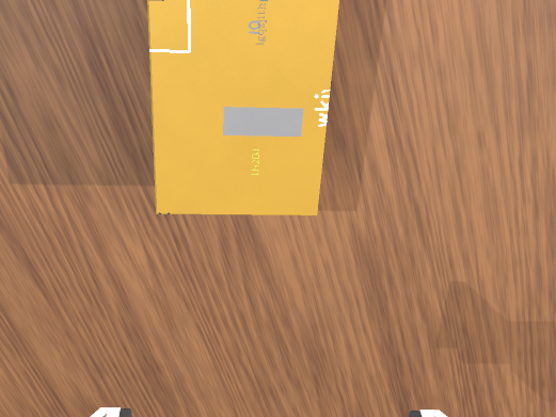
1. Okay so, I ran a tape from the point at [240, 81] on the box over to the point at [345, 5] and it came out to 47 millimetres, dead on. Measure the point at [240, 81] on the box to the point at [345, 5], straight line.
47 millimetres
